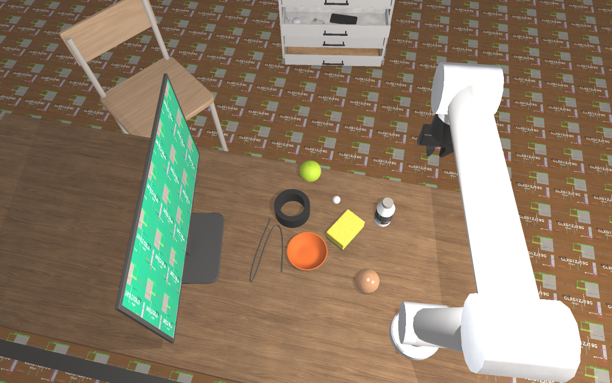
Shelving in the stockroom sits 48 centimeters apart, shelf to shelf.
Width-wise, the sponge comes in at 7 centimeters.
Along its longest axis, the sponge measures 11 centimeters.
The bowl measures 12 centimeters across.
